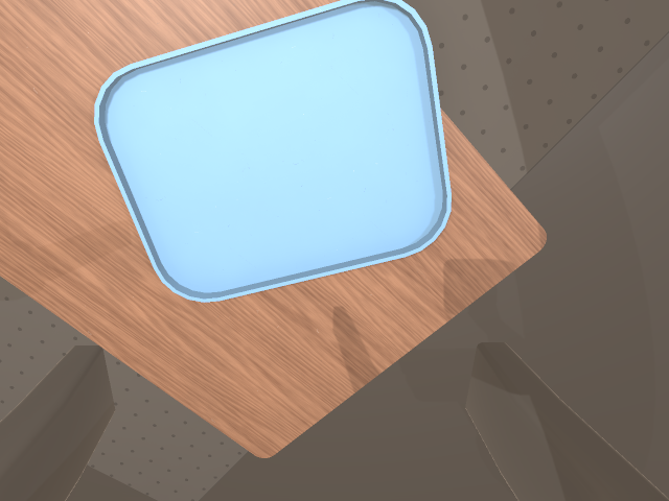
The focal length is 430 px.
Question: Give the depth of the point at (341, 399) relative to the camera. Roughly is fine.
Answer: approximately 48 cm

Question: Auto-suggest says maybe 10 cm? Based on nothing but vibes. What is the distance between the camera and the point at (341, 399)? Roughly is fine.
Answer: approximately 48 cm

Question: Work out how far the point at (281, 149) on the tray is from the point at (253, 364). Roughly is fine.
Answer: approximately 23 cm

